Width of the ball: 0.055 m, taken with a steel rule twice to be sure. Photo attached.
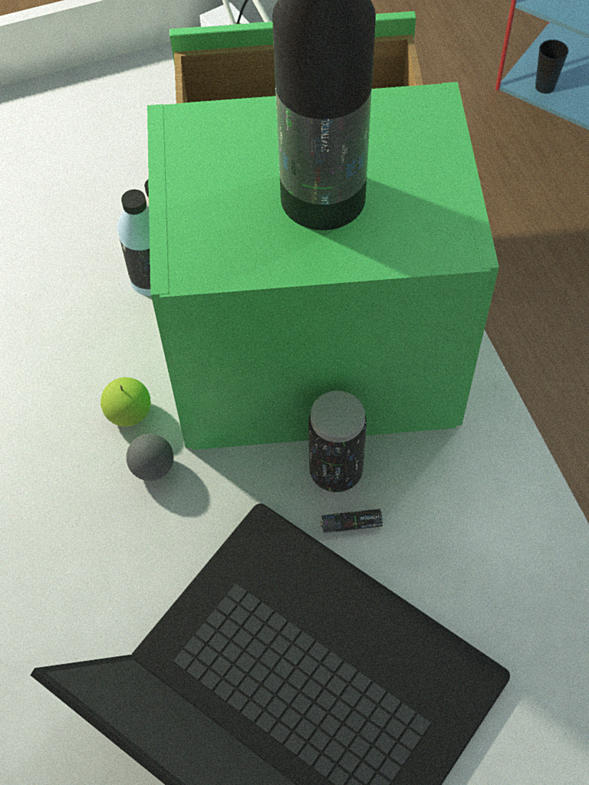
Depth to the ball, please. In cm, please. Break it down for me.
Actual size = 5.5 cm (as stated)
Endpoints: (133, 474), (166, 441)
Apparent size = √((166 - 133)² + (474 - 441)²) = 47 px
Focal length ≈ 1090 px
Distance from the camera = focal length · actual size / apparent size = 1090 · 5.5 / 47 = 127.6 cm
